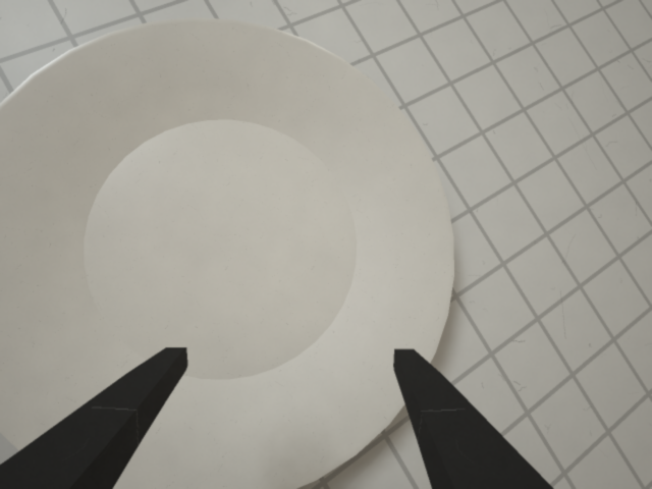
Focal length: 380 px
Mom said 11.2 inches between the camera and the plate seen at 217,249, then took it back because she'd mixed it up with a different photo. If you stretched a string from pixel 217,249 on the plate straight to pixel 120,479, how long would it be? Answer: 4.7 inches
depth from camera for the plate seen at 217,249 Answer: 8.6 inches
